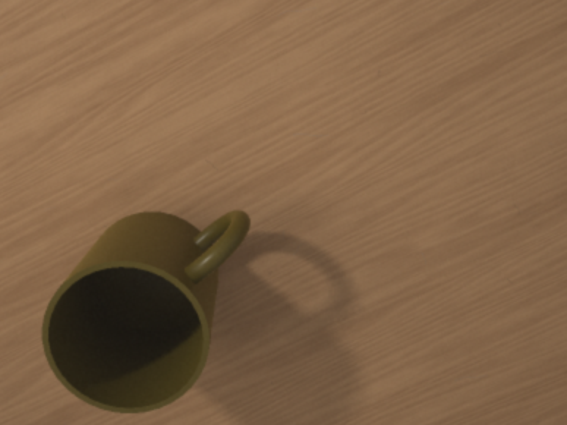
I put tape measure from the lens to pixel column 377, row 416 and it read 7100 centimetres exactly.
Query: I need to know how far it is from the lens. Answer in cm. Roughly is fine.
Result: Roughly 40 centimetres. The 7100 centimetres figure must have the wrong number or unit.
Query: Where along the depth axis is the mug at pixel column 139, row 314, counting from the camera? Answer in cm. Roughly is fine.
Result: About 36 centimetres from the camera.
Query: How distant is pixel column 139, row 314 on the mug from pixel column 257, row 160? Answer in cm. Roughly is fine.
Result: Just about 12 centimetres.
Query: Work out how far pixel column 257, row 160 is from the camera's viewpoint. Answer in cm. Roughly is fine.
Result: Somewhere near 35 centimetres.
